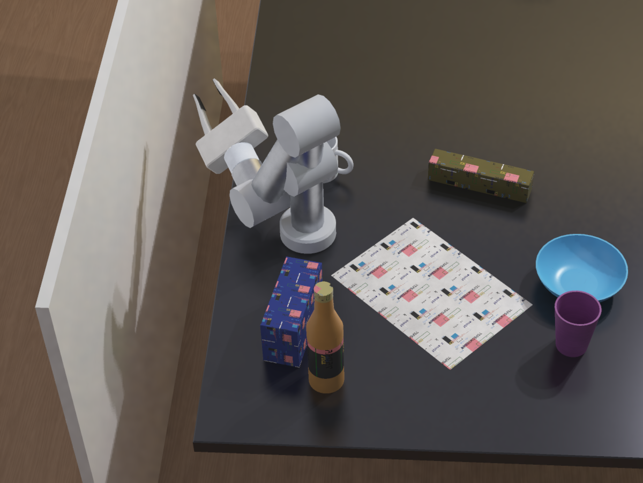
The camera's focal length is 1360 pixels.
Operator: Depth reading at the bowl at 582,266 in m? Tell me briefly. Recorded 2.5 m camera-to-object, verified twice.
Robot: That's 2.5 m.
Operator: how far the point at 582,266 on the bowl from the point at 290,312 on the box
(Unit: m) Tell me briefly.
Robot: Straight line: 0.6 m.
